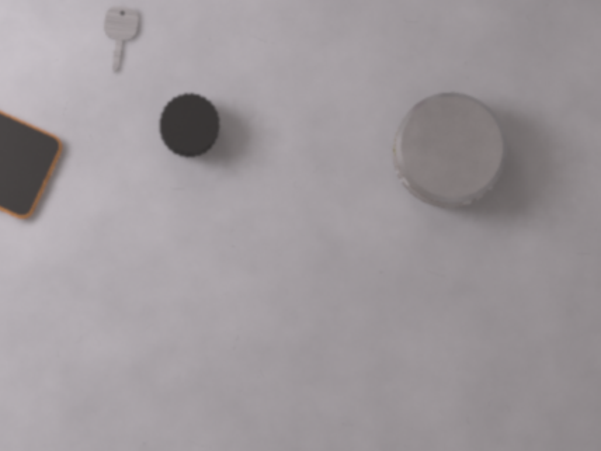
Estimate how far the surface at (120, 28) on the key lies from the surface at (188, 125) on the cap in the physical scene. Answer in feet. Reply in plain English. Roughly 0.3 ft.
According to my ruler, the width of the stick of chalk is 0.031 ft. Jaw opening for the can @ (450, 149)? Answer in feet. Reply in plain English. Around 0.3 ft, I'd say.
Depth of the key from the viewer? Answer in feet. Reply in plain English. It's about 7.7 ft away.
